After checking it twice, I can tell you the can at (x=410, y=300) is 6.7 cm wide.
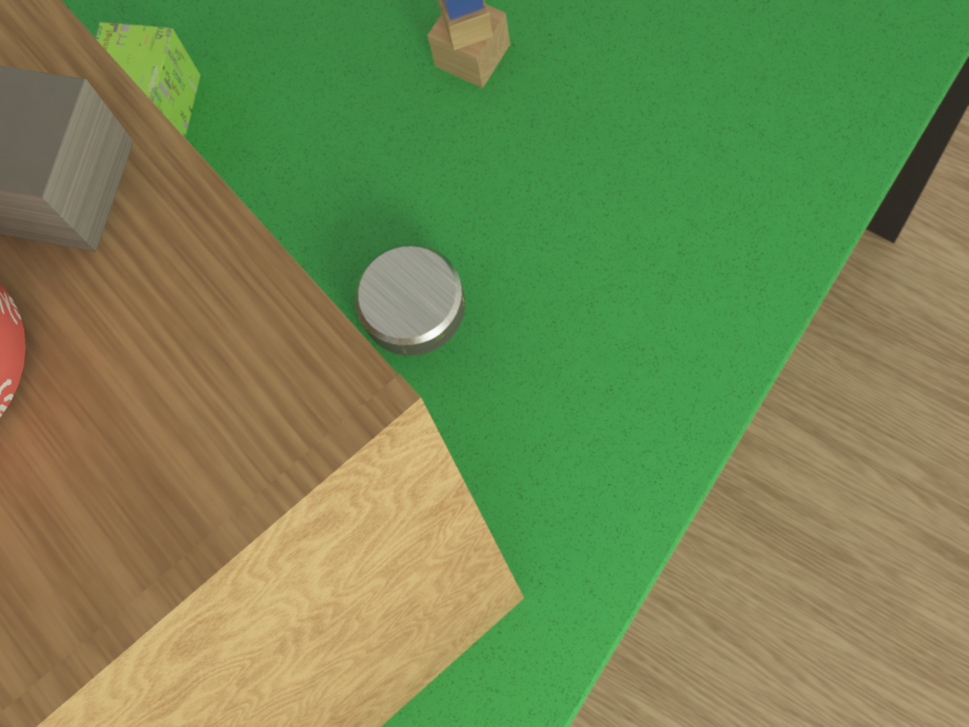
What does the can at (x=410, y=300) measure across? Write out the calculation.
Physical span ≈ 6.7 cm (your figure)
So the width is 6.7 cm.
